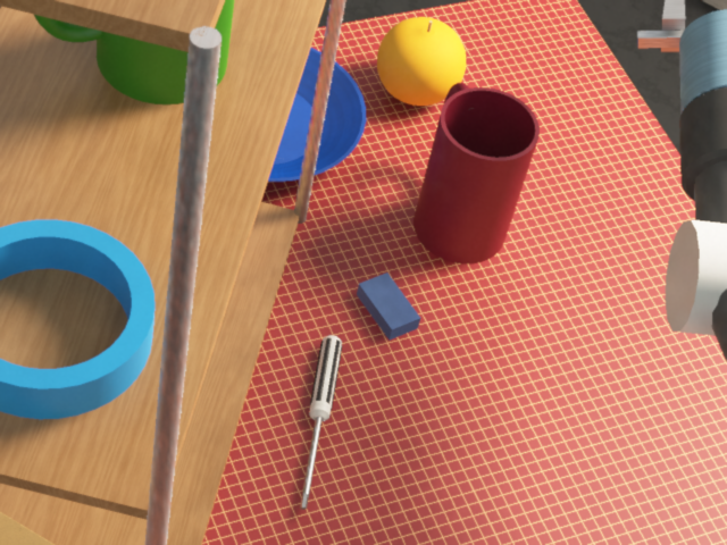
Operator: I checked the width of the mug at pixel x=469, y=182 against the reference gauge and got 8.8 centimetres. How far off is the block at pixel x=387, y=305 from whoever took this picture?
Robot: about 151.2 centimetres
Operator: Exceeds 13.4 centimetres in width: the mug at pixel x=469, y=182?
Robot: no
